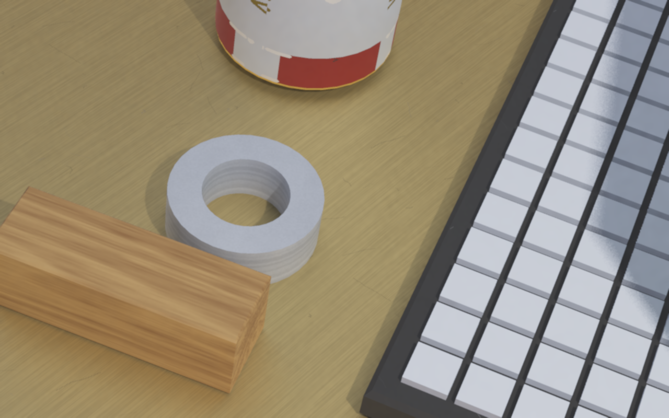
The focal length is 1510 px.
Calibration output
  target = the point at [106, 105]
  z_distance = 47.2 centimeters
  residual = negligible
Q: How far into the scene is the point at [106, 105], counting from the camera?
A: Depth: 47.2 centimeters.
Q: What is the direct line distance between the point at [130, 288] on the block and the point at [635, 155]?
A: Straight line: 16.7 centimeters.
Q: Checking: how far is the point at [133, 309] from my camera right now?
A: 39.5 centimeters from the camera.
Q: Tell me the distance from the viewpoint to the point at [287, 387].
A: It's 41.2 centimeters away.
